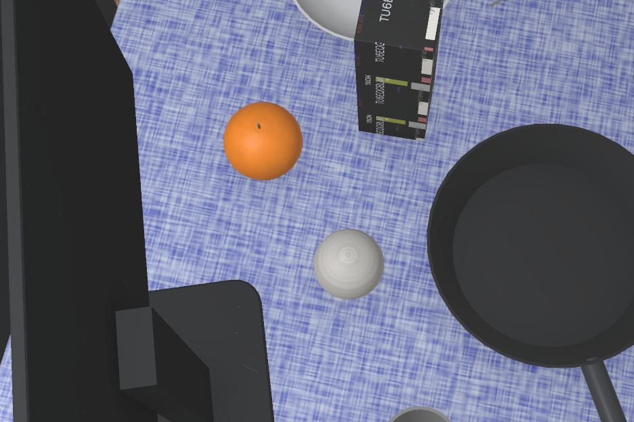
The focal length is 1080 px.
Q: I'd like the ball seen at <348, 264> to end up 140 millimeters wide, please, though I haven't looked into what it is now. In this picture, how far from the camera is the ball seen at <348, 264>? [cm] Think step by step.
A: True size ≈ 6.5 cm
Endpoints: (313, 264), (384, 264)
Size in pixels = 384 - 313 = 71 px
Distance = focal length · true size / size in pixels = 1080 · 6.5 / 71 = 98.9 cm
